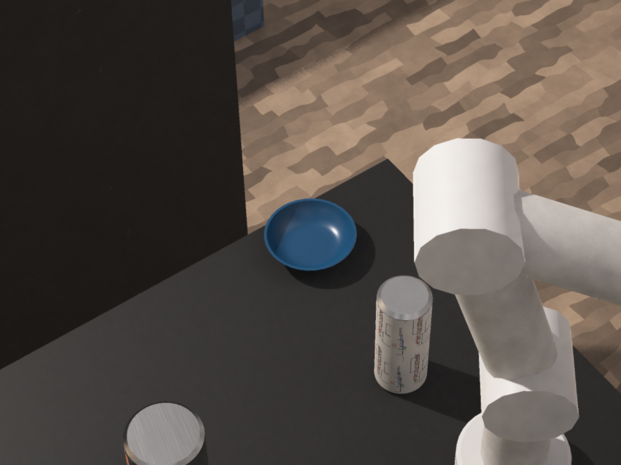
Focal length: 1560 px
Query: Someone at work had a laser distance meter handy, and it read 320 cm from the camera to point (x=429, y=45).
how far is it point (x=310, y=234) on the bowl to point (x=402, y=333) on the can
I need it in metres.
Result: Approx. 0.27 m
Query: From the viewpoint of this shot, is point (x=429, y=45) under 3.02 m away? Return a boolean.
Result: False
